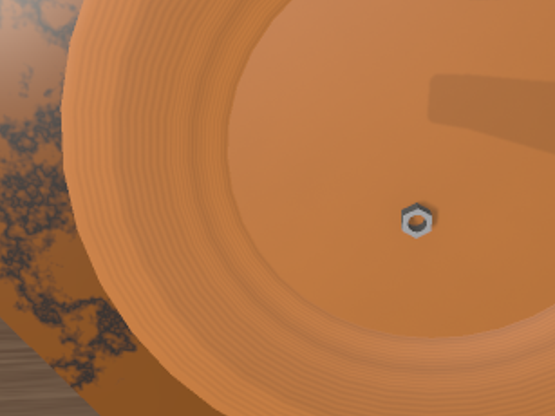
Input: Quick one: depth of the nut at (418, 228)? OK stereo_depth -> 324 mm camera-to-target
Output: 324 mm
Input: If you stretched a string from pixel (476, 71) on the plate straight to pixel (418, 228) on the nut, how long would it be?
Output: 68 mm
